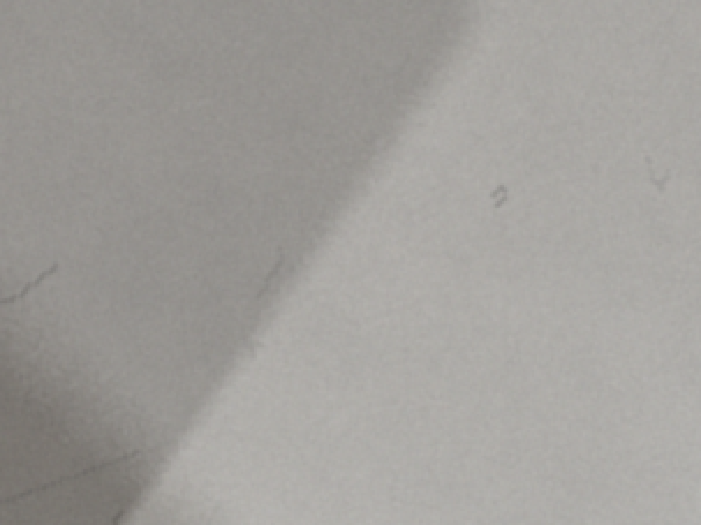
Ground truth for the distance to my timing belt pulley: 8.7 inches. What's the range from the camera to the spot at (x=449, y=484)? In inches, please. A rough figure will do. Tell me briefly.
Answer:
Estimated at 3 inches.
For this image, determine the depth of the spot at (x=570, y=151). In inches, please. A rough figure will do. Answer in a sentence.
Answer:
I'd say 3 inches.
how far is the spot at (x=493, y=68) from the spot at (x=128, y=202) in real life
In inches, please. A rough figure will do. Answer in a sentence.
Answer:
It's about 1 inch.
